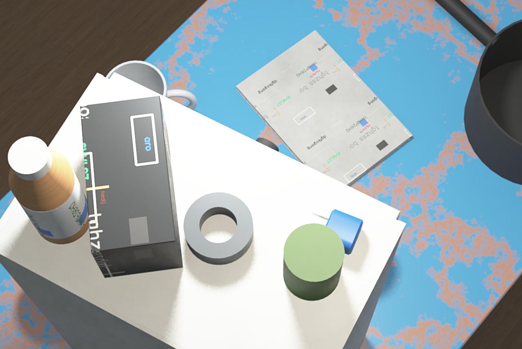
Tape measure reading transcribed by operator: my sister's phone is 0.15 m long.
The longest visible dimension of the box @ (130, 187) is 0.14 m.
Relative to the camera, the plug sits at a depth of 0.86 m.
